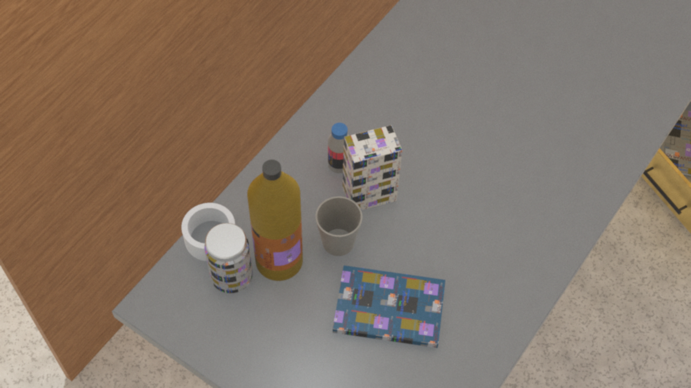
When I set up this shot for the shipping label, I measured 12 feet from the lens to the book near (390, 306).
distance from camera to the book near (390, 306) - 12 feet
